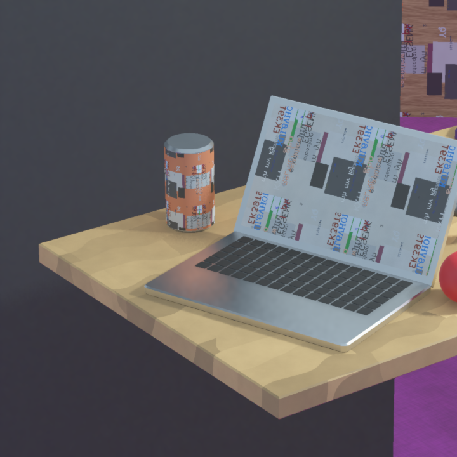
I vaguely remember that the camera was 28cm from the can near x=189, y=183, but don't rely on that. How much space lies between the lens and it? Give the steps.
True span ≈ 6.5 cm
Endpoints: (165, 183), (213, 182)
Span in the image = √((213 - 165)² + (183 - 182)²) = 48 px
Focal length ≈ 2330 px
Depth = focal length · true span / span in the image = 2330 · 6.5 / 48 = 315.5 cm
